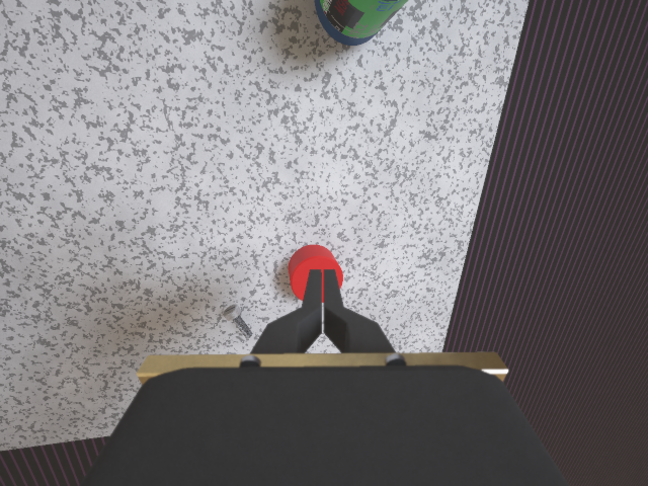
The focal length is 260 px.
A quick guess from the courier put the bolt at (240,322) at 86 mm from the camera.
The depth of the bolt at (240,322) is 248 mm.
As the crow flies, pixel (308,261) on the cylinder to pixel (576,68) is 1428 mm.
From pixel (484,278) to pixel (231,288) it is 1342 mm.
